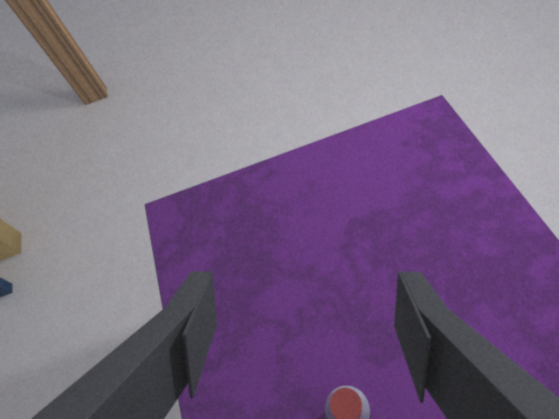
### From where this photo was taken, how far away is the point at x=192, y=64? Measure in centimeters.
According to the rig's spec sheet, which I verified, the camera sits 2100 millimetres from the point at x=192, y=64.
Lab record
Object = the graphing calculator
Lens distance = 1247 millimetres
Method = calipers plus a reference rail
210

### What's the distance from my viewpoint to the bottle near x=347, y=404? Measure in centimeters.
39.7

